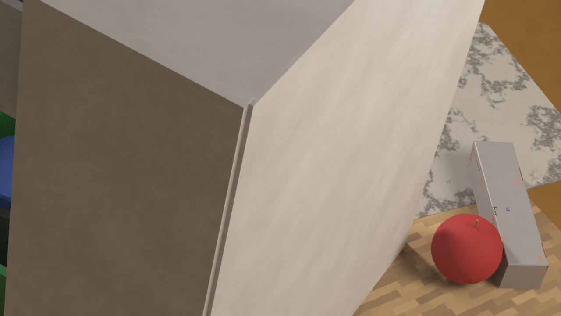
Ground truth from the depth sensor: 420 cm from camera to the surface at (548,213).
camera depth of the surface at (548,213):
420 cm.
